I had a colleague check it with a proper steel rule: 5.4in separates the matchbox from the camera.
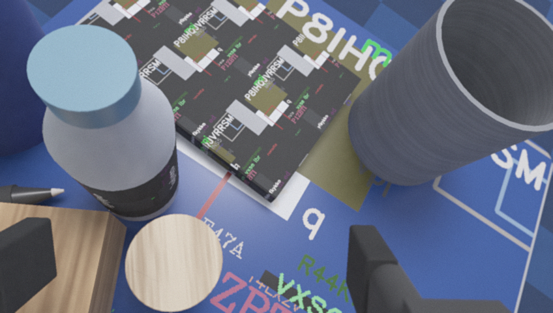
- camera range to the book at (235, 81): 10in
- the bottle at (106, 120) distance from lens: 4in
